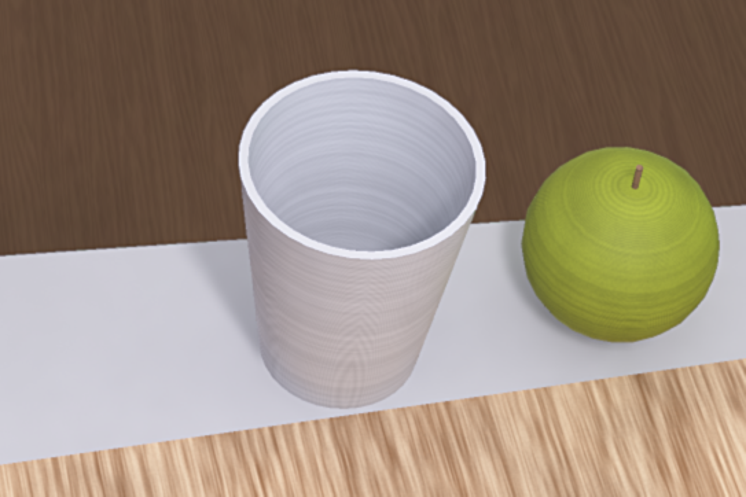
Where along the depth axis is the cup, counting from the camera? Approx. 932mm
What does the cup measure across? Approx. 76mm
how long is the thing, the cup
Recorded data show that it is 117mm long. 117mm
